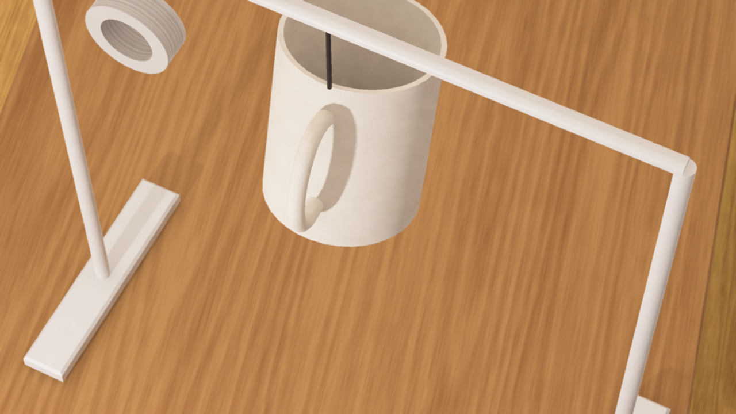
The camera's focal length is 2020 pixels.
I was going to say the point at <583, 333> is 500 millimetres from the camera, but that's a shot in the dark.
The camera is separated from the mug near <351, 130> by 1071 millimetres.
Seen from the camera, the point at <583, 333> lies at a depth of 1374 millimetres.
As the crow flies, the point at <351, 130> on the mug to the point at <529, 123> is 413 millimetres.
